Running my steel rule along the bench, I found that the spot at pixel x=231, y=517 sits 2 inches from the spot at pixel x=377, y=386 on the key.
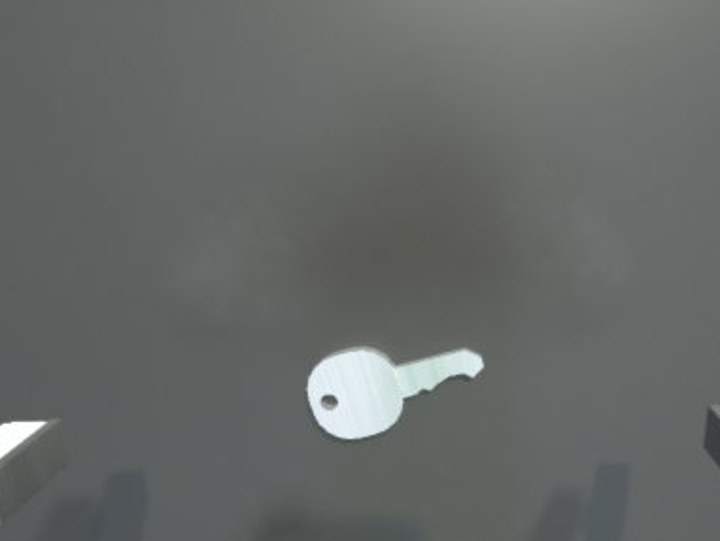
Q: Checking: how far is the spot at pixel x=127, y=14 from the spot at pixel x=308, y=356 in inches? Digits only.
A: 3
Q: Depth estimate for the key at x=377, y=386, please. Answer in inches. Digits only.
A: 5
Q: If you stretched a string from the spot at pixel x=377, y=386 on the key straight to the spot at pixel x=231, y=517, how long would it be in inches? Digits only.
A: 2
